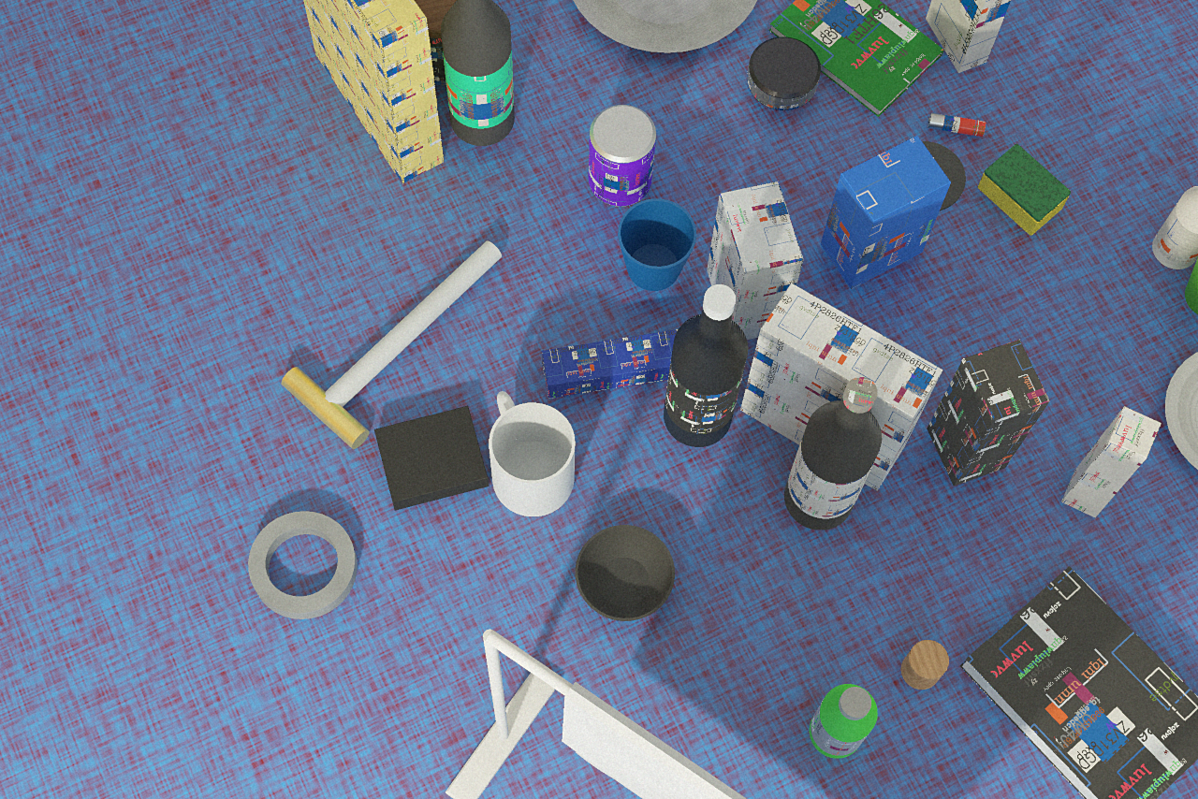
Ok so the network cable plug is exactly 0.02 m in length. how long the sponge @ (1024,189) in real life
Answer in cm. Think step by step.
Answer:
Depth ~ 207.7 cm
Opposite edges: (994, 162), (1053, 216)
Apparent size = sqrt((1053 - 994)**2 + (216 - 162)**2) = 80 px
Focal length ~ 1820 px
True size = depth * apparent size / focal length = 207.7 * 80 / 1820 = 9.1 cm
